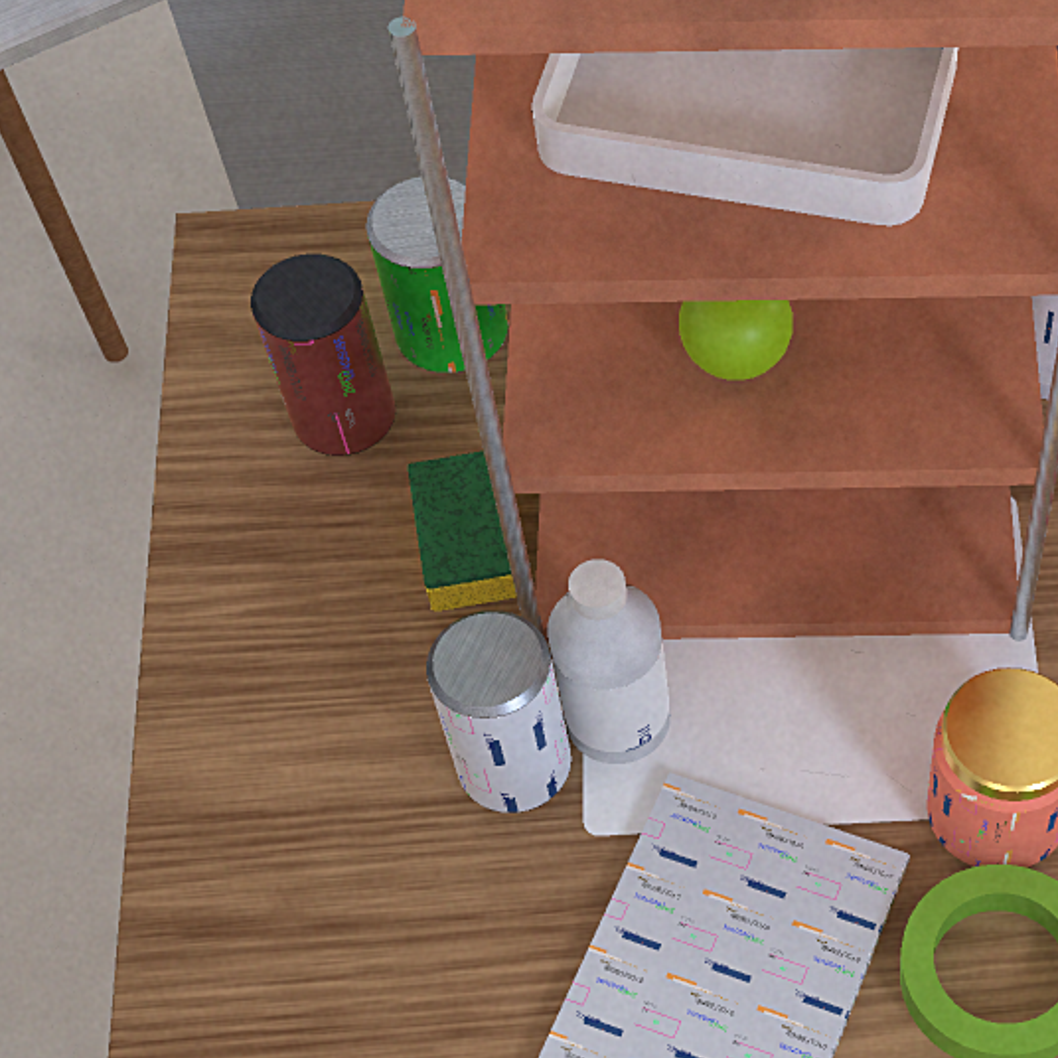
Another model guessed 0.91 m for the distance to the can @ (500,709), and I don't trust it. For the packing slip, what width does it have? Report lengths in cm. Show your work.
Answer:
Depth: about 110.7 cm
Endpoints: (443, 727), (557, 695)
Size in the image = sqrt((557 - 443)^2 + (727 - 695)^2) = 118 px
Focal length: about 2070 px
Real size = depth * size in the image / focal length = 110.7 * 118 / 2070 = 6.3 cm
